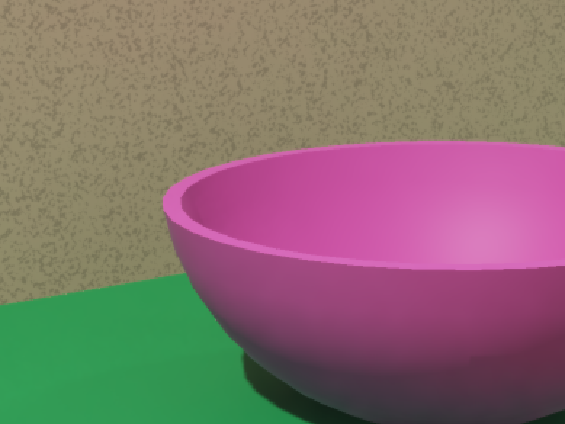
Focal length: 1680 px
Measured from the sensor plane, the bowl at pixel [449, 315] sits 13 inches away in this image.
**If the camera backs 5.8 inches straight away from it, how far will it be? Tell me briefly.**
That would be 18.8 inches.

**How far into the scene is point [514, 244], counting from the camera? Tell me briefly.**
The distance from the camera to point [514, 244] is 17.2 inches.

